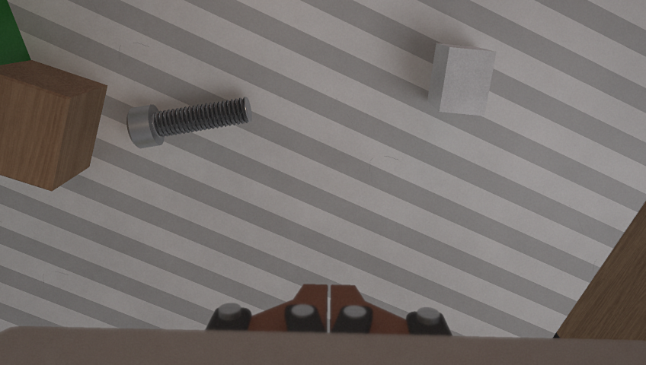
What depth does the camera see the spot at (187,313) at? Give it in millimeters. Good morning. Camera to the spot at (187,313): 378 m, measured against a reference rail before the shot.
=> 378 m can't be right. It looks like about 378 mm.
